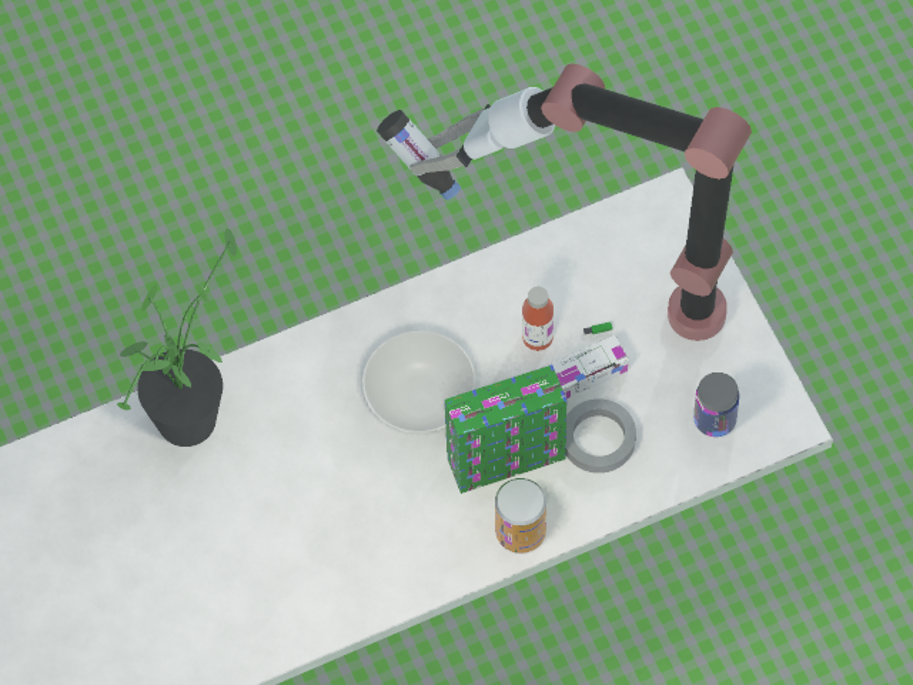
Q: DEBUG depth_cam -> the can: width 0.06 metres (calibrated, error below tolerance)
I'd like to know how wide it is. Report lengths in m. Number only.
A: 0.06
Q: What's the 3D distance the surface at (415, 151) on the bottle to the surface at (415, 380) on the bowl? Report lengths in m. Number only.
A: 0.29
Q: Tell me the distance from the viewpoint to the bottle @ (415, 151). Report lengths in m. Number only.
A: 4.65
